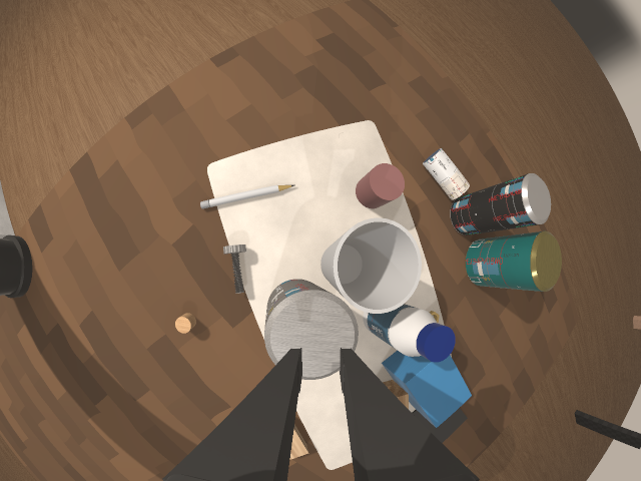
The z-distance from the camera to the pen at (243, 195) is 11.4 inches.
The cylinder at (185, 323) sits 10.1 inches from the camera.
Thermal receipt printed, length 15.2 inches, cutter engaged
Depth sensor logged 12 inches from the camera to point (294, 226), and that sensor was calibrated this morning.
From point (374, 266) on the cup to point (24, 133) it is 65.9 inches.
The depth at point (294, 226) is 12 inches.
